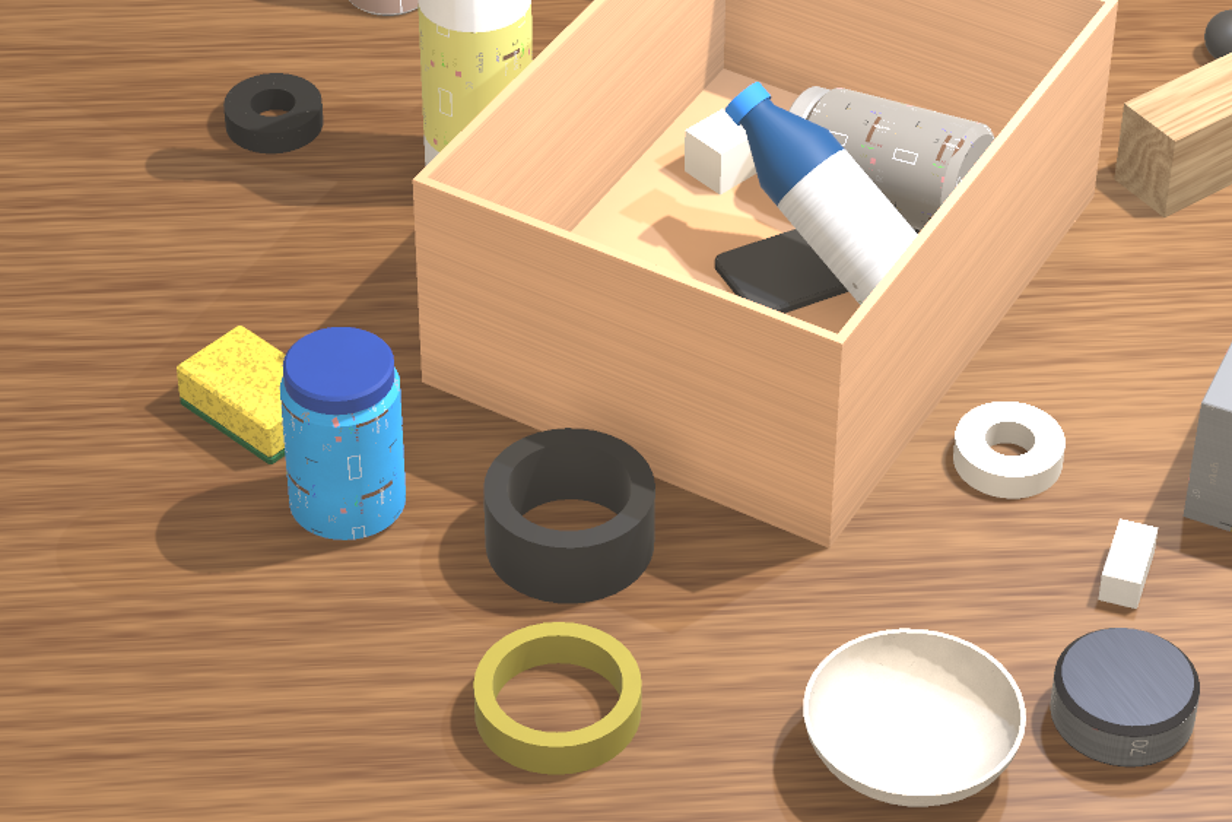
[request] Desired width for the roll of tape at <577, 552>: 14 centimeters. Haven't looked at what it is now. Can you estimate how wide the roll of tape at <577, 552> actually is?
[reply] Approx. 10 centimeters
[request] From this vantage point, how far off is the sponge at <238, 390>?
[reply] Approx. 210 centimeters
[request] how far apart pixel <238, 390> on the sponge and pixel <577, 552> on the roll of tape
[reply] Approx. 27 centimeters
